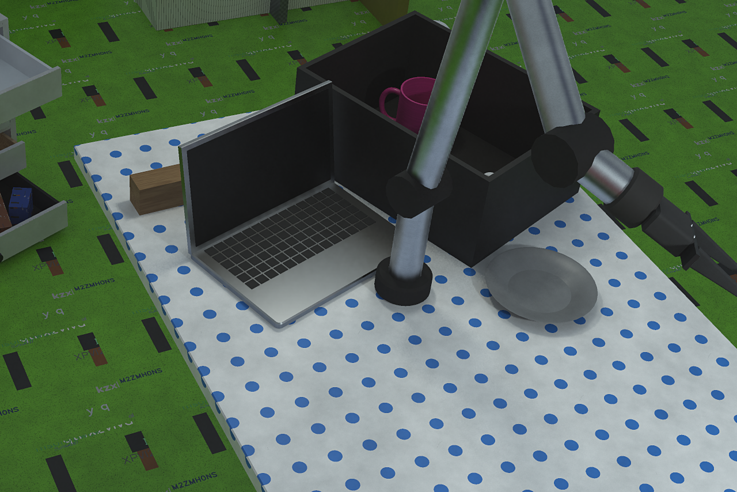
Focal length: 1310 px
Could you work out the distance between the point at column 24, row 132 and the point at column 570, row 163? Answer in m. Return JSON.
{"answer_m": 2.62}
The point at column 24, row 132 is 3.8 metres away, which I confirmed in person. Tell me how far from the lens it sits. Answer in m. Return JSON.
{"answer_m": 3.8}
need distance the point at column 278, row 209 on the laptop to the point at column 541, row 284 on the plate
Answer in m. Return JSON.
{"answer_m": 0.44}
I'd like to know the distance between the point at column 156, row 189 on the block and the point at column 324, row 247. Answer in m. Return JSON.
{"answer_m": 0.28}
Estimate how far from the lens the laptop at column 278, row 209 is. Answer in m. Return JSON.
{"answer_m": 2.11}
